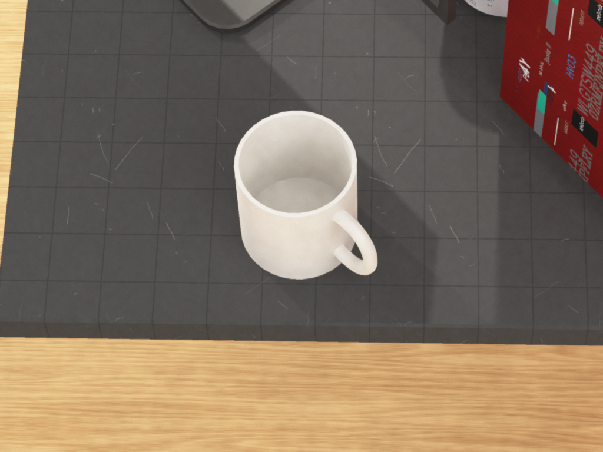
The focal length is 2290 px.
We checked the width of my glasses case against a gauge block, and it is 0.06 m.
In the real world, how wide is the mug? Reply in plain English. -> roughly 0.08 m
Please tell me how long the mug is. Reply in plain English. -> Somewhere around 0.12 m.
